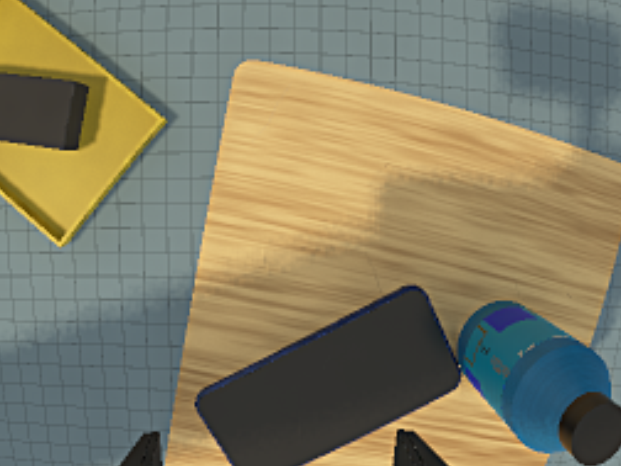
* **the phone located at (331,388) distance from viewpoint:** 32.1 cm.
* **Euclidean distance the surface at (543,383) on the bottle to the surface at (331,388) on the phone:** 12.6 cm.
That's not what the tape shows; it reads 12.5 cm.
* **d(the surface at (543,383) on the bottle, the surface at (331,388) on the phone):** 12.5 cm.
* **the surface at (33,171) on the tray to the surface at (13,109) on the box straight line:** 4.2 cm.
